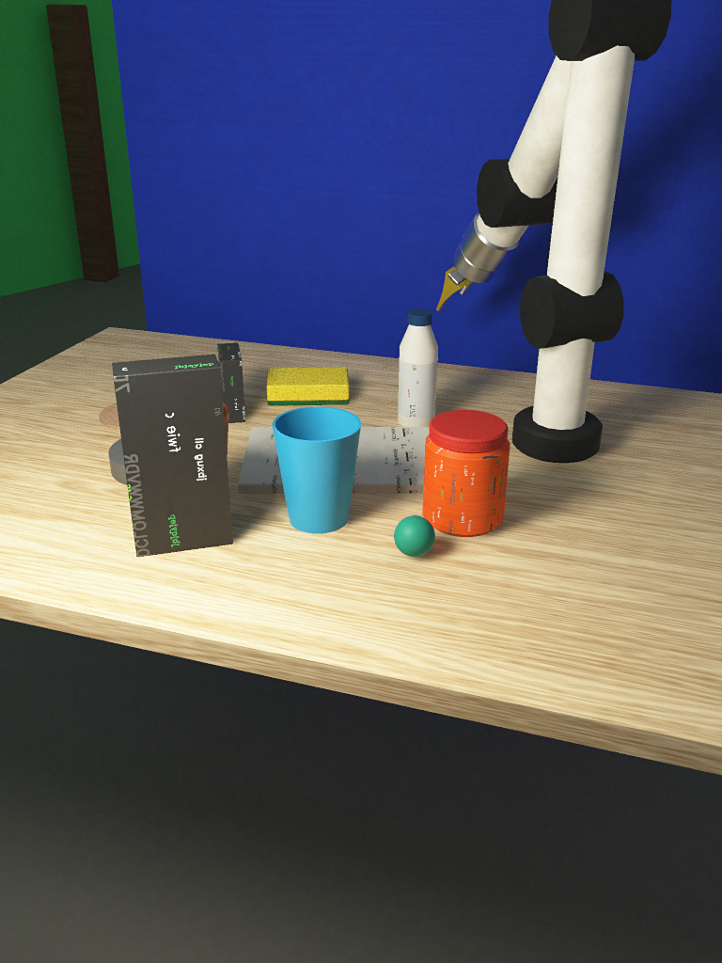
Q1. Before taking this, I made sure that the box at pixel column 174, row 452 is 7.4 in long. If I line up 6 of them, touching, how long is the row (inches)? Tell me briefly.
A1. That would be 44.4 in.

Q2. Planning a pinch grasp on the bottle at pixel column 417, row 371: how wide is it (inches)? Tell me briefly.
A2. 1.8 in

